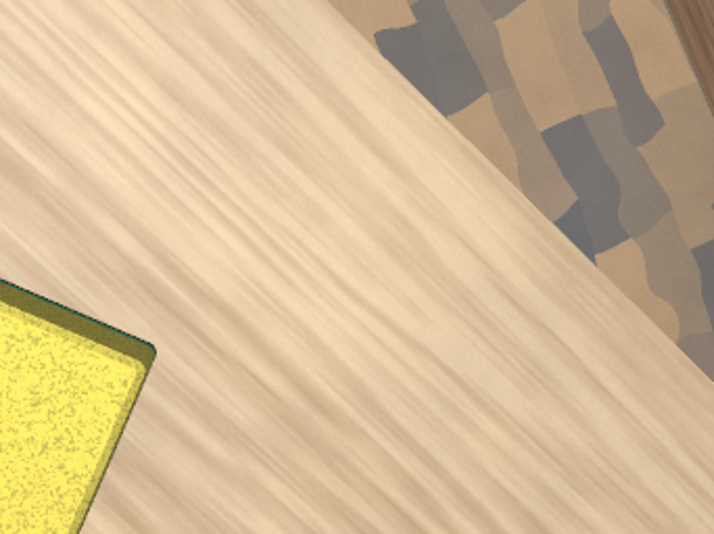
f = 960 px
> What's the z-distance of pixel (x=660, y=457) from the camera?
29 cm
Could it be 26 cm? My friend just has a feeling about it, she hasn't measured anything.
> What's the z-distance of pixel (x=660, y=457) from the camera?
29 cm
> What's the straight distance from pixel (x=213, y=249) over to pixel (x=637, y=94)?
13 cm
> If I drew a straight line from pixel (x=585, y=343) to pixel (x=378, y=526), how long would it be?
8 cm
